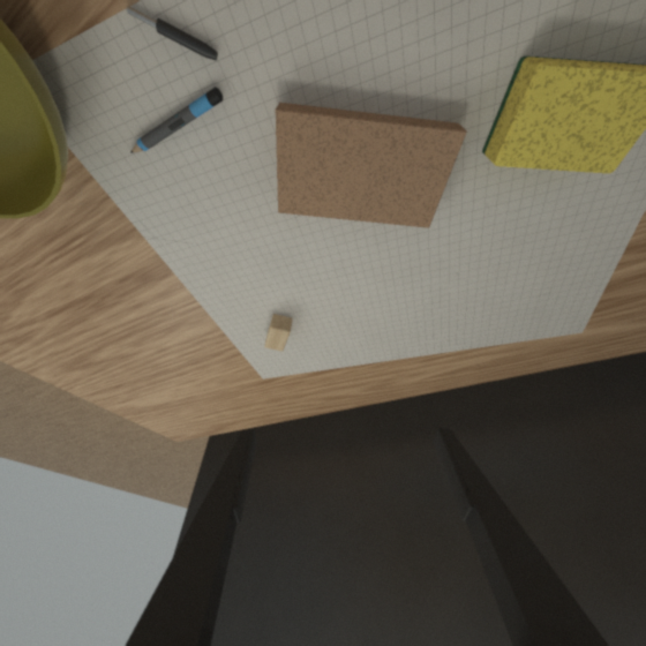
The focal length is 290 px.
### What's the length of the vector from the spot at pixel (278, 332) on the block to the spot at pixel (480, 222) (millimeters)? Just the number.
252

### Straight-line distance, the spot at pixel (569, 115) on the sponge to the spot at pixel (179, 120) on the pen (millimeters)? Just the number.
272

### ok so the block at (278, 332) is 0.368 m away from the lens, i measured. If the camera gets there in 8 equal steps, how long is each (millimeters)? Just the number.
46

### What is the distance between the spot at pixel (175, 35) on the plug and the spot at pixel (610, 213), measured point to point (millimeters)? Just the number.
379

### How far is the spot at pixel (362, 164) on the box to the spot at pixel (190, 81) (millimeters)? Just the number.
136

